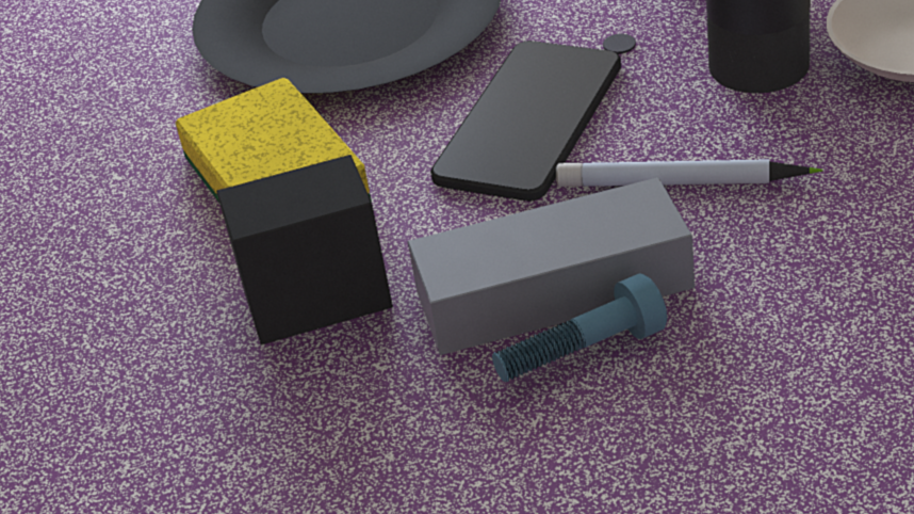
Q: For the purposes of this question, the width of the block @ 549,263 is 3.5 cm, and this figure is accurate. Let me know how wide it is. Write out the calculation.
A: Physical span ≈ 3.5 cm (your figure)
There's nothing to calculate: the width is 3.5 cm.
